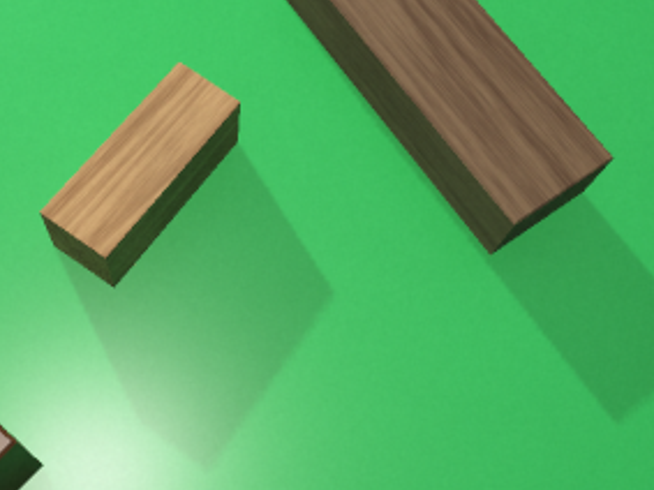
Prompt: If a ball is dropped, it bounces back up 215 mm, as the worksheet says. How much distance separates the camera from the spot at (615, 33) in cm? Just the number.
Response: 33.8

